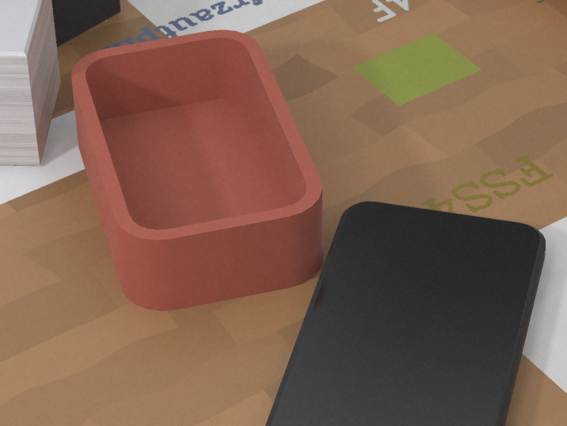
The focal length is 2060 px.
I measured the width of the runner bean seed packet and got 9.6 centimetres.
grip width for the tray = 7.3 centimetres.
